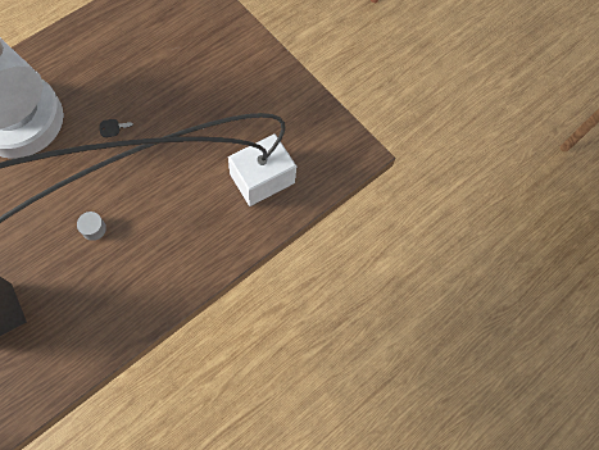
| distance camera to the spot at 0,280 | 25.6 inches. |
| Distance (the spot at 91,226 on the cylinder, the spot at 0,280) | 4.9 inches. |
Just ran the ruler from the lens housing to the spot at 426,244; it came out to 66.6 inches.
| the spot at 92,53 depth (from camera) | 32.3 inches. |
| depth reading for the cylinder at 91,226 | 27.5 inches. |
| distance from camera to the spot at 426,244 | 66.6 inches. |
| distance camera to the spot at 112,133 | 30.3 inches. |
